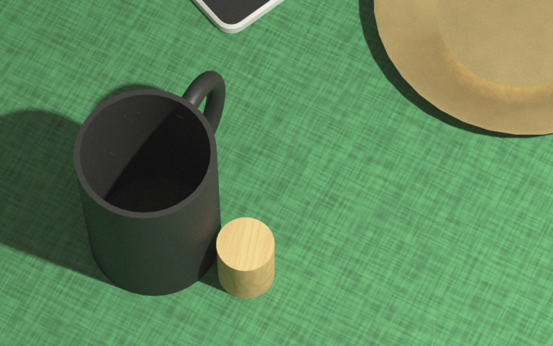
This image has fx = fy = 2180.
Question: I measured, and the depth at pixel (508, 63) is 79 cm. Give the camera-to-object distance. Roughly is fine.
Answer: Depth: 79 cm.

